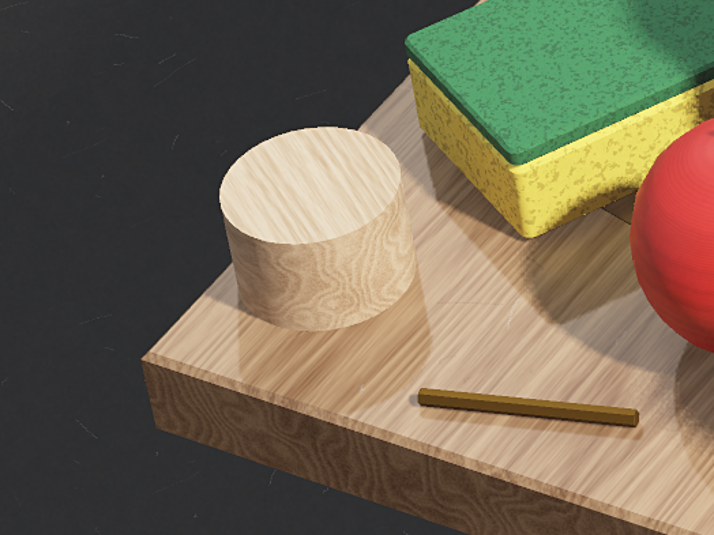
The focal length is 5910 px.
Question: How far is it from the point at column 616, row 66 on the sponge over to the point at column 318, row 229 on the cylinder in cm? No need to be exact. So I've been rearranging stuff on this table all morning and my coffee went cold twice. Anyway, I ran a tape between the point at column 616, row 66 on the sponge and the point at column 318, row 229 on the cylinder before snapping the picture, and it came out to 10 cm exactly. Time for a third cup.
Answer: 10

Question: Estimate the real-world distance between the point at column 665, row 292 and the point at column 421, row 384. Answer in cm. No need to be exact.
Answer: 8

